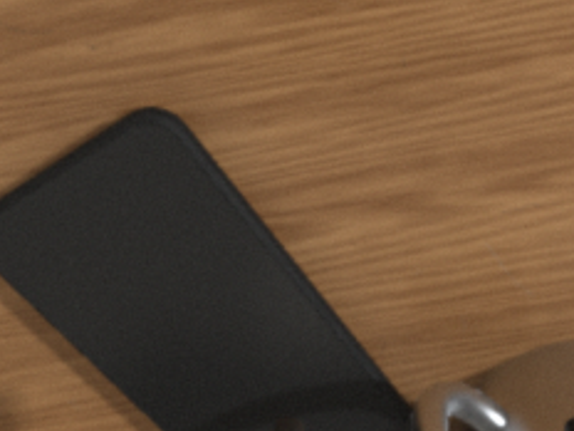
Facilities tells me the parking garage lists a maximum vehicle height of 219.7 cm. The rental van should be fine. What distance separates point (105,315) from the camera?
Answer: That's 25.5 cm.
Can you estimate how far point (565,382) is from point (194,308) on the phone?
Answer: About 11.2 cm.
